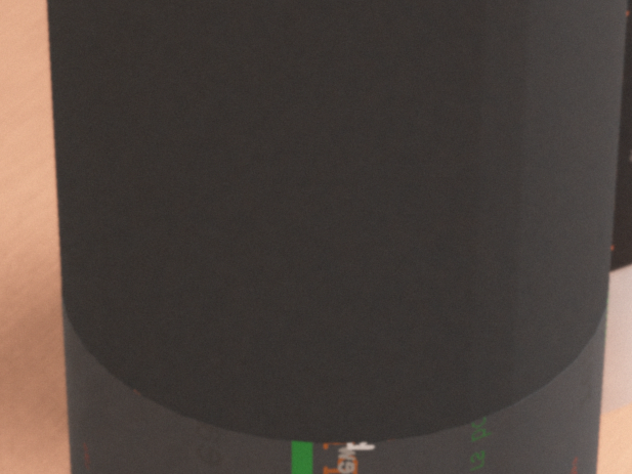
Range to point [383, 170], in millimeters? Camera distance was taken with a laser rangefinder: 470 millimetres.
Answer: 470 millimetres
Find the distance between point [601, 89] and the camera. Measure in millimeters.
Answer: 490 millimetres
